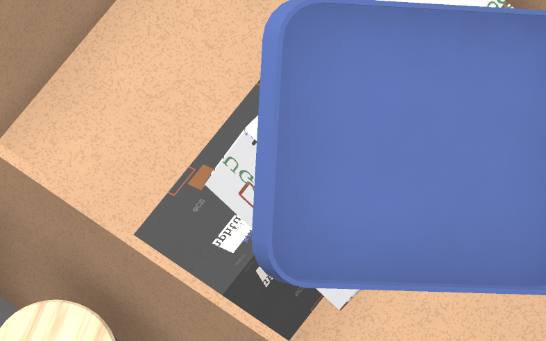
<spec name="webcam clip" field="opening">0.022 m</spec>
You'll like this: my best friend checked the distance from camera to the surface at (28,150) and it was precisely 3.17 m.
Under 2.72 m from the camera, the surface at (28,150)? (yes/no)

no

